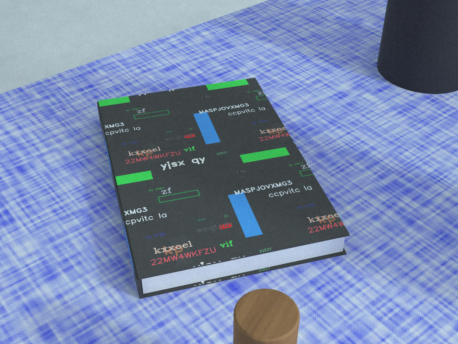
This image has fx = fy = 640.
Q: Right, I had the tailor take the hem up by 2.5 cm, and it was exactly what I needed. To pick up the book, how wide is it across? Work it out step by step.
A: Depth: about 38.9 cm
Opposite edges: (117, 200), (304, 159)
Size in pixels = sqrt((304 - 117)^2 + (200 - 159)^2) = 191 px
Actual size = depth * size in pixels / focal length = 38.9 * 191 / 640 = 11.6 cm
